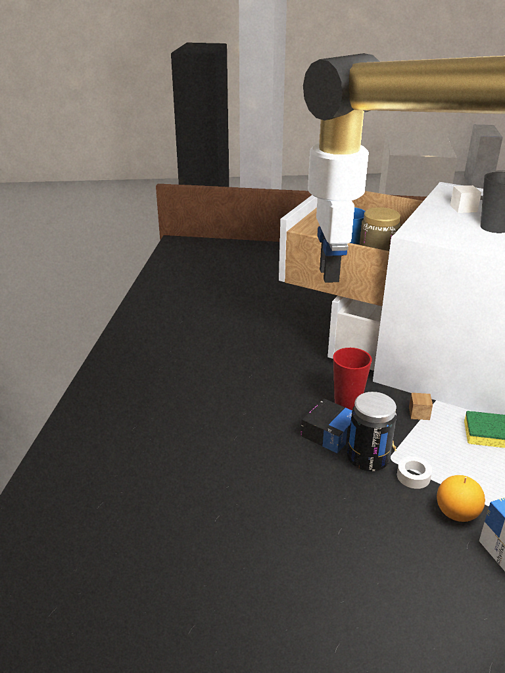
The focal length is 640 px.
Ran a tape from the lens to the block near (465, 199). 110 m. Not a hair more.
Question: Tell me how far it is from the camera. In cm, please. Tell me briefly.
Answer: About 114.3 cm, going by the photo. Is 110 m a typo?

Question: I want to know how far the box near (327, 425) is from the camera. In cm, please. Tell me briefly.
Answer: Estimated at 105.5 cm.

